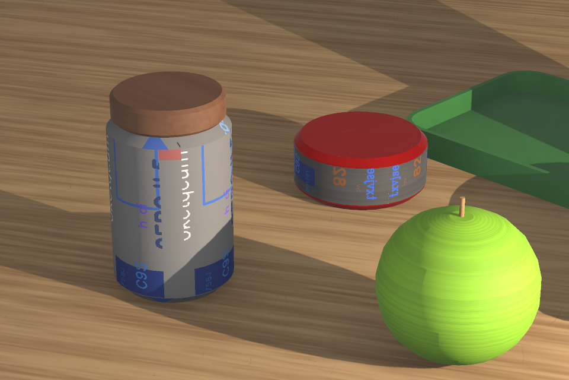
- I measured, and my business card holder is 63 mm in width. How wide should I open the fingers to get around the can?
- 83 mm
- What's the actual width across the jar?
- I'd put it at 67 mm.
